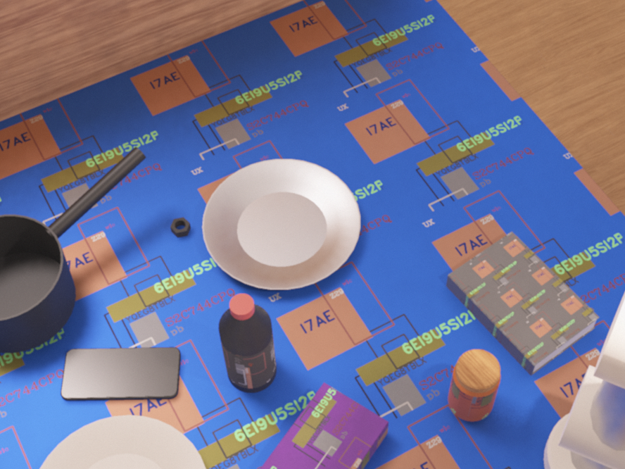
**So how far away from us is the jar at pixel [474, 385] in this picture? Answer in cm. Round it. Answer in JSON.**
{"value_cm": 131}

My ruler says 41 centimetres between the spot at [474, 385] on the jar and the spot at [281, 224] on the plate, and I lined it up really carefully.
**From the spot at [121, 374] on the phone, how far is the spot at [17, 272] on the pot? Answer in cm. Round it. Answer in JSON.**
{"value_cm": 23}

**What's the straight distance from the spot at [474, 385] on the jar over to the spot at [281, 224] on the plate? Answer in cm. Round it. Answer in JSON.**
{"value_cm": 41}

